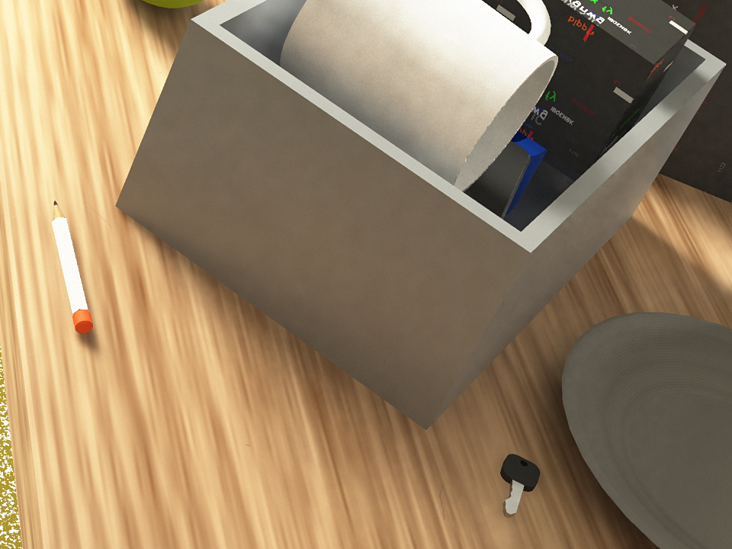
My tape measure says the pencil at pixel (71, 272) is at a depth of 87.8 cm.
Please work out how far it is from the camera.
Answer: The range from the camera to the pencil at pixel (71, 272) is 87.8 cm.
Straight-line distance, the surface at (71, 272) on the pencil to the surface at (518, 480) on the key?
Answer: Taking depth into account, the surface at (71, 272) on the pencil and the surface at (518, 480) on the key are 24.1 cm apart.
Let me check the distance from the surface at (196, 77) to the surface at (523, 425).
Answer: Taking depth into account, the surface at (196, 77) and the surface at (523, 425) are 24.5 cm apart.
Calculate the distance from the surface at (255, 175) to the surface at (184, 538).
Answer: The straight-line distance between the surface at (255, 175) and the surface at (184, 538) is 19.7 cm.
